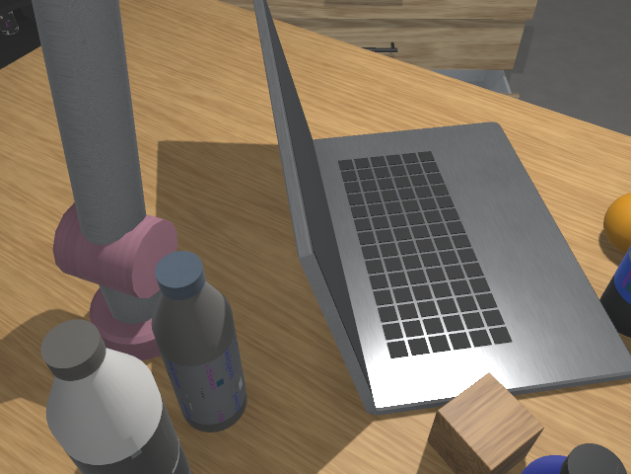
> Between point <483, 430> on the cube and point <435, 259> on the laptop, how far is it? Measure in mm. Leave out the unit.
201
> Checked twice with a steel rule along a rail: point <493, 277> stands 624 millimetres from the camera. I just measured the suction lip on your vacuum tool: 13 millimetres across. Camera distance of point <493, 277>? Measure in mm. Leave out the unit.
624
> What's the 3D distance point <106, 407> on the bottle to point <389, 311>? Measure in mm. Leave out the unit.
310
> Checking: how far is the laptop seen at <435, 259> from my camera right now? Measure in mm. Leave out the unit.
639
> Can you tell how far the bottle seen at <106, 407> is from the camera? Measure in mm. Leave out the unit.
356
